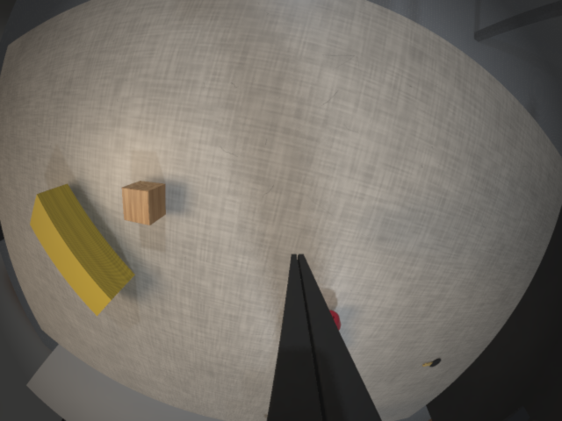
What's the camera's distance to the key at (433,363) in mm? 253
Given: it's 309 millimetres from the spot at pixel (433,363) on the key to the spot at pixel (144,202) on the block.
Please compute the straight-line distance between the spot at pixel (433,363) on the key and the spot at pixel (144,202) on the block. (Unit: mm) 309
